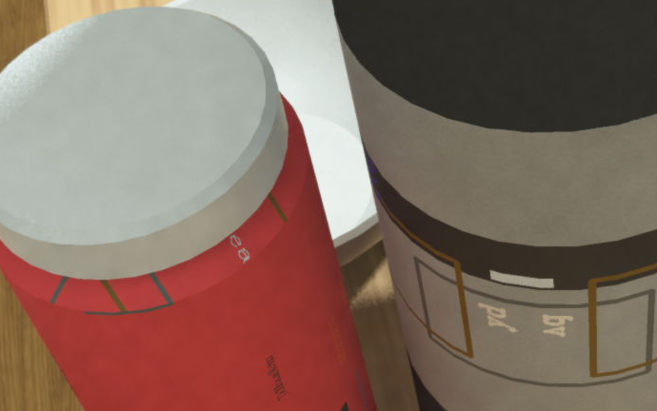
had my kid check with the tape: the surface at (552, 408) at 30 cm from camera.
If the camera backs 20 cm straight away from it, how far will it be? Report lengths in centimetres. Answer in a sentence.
It works out to 50 cm.
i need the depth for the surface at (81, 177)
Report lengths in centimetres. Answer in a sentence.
That's 25.6 cm.
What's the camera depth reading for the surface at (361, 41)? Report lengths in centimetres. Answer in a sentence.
That's 24.2 cm.
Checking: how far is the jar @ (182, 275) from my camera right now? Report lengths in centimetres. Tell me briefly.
25.8 cm.
